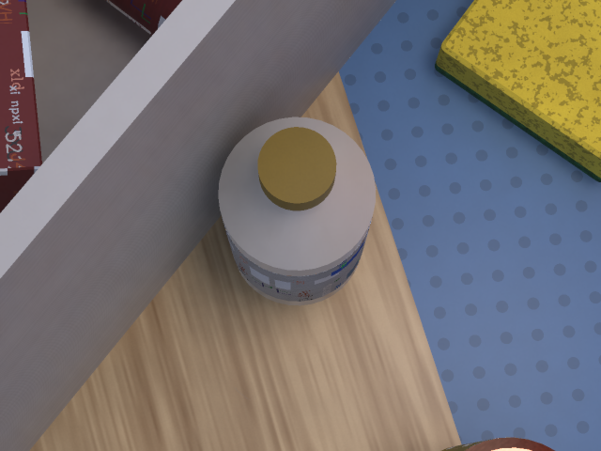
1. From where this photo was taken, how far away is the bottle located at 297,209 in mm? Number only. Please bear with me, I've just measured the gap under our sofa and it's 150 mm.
455
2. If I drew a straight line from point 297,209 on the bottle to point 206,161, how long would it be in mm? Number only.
59
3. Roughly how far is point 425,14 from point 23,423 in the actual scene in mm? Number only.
289
